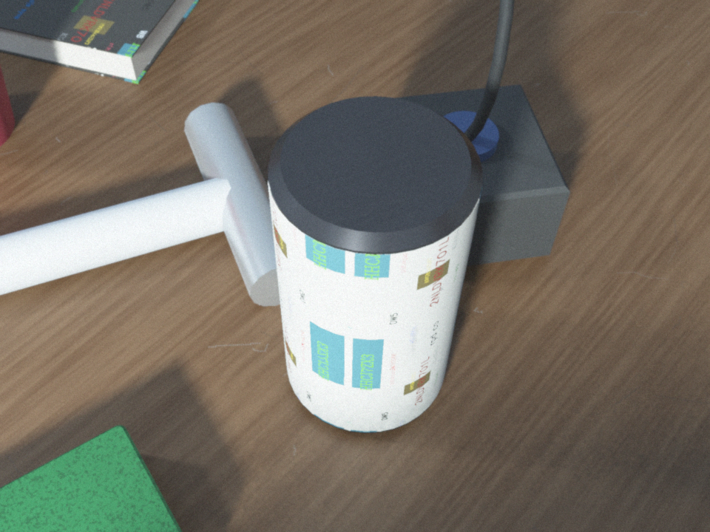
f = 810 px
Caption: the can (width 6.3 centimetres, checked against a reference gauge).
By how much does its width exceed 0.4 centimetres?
5.9 centimetres
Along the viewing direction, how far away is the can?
Approximately 23.2 centimetres
